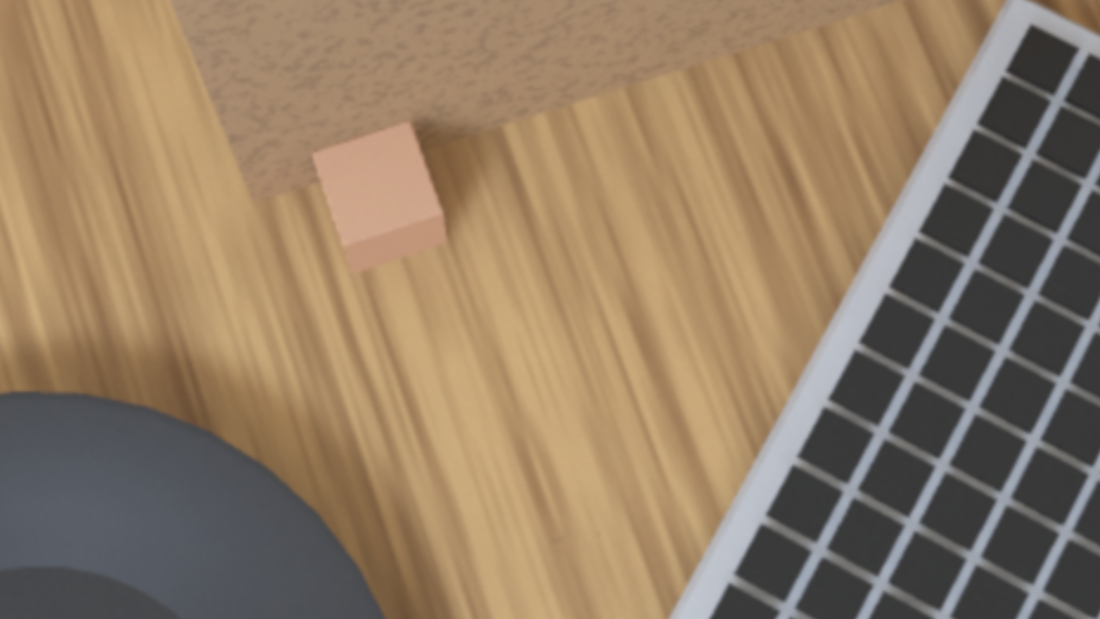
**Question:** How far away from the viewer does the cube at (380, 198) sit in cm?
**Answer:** around 57.6 cm

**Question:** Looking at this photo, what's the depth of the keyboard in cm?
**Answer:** around 56.4 cm

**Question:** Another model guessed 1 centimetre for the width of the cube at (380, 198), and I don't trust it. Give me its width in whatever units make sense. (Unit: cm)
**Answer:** around 3 cm

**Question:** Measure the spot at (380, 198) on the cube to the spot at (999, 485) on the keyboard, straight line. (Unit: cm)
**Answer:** around 19.1 cm

